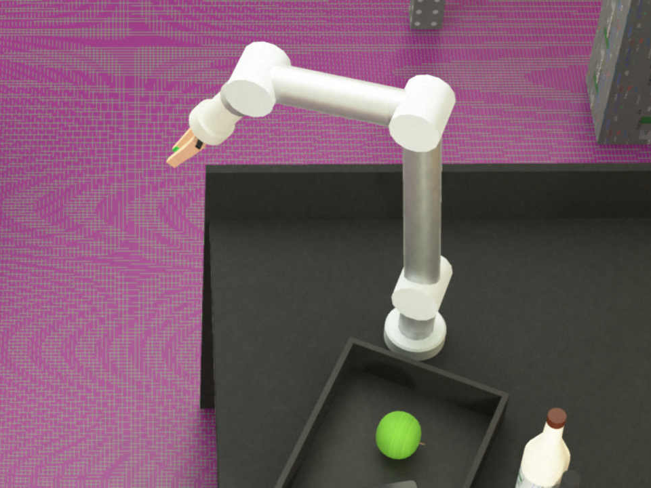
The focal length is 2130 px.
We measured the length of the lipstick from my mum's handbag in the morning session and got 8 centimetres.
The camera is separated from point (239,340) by 386 centimetres.
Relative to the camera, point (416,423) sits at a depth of 368 centimetres.
